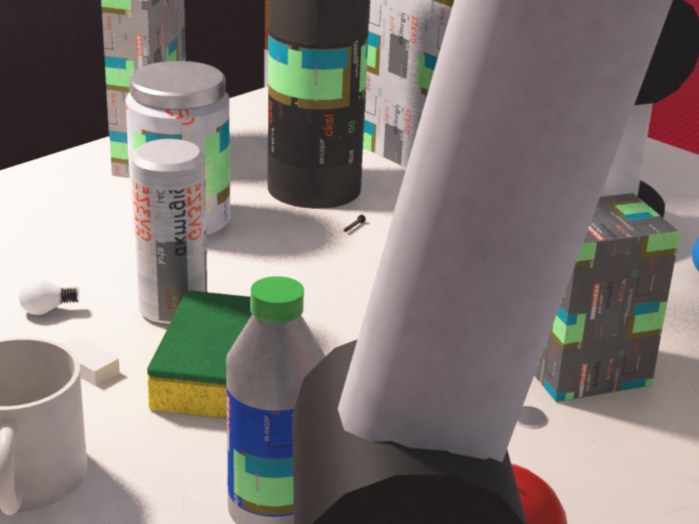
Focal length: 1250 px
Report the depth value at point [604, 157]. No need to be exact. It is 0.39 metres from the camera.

Depth: 0.39 metres.

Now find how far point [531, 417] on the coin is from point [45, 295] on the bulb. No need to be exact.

Straight line: 0.33 metres.

